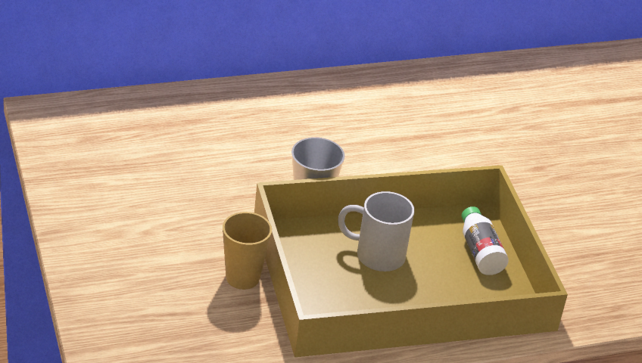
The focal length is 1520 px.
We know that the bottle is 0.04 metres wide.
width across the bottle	0.04 metres.
